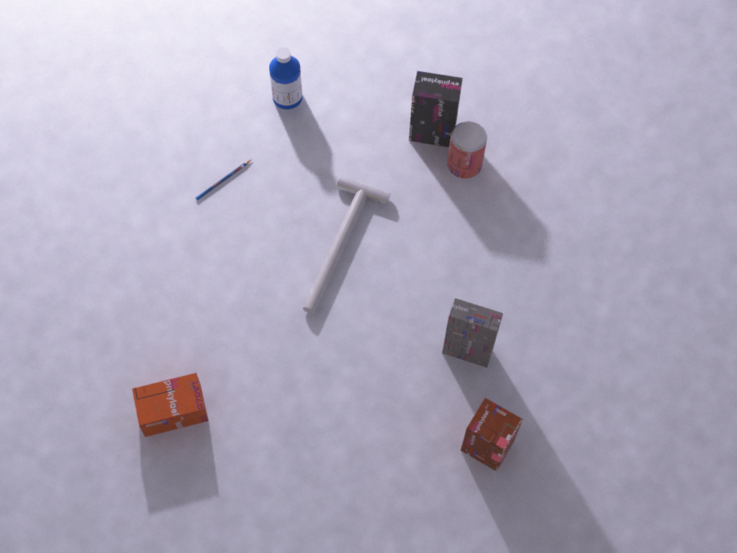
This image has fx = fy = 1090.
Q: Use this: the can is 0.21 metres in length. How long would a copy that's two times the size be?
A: 0.42 metres
